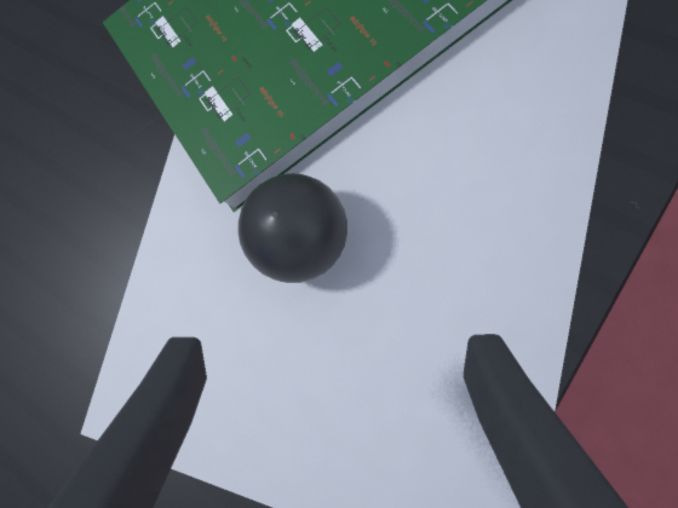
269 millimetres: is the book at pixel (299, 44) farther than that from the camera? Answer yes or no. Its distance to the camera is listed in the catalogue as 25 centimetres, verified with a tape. no
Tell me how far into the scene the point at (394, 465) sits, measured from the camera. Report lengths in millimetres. 220
